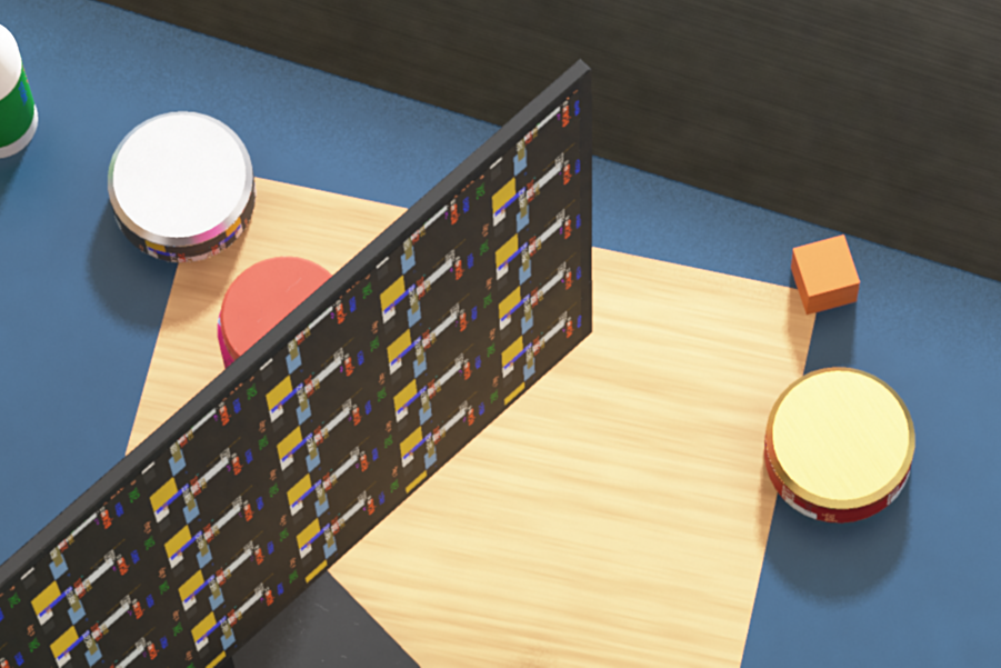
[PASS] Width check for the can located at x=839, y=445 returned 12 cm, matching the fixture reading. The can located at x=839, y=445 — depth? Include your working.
Actual size = 12.0 cm (given)
Opposite edges: (766, 437), (913, 453)
Size in the image = sqrt((913 - 766)**2 + (453 - 437)**2) = 148 px
Focal length ~ 4230 px
Distance from the camera = focal length * actual size / size in the image = 4230 * 12.0 / 148 = 343.0 cm
